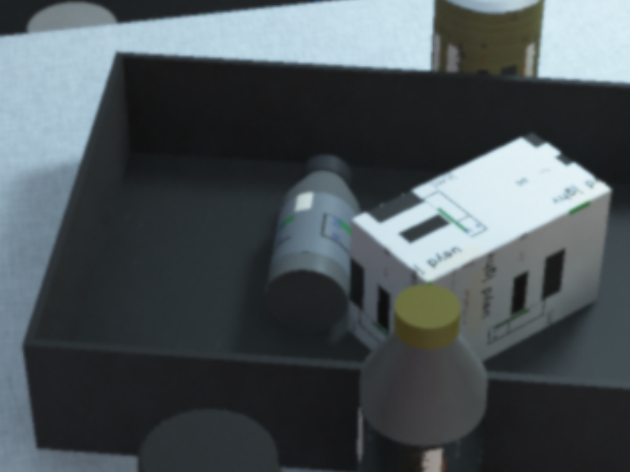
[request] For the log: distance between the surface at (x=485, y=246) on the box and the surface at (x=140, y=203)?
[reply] I'd say 25.1cm.
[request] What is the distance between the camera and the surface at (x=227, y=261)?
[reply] I'd say 110.5cm.
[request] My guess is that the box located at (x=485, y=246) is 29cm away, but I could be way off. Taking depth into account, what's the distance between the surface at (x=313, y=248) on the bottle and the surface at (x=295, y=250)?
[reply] 1cm or so.
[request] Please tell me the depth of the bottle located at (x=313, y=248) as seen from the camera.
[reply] About 104.3cm from the camera.
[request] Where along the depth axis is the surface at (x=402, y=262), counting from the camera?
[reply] That's 98.1cm.
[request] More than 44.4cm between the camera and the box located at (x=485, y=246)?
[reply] yes
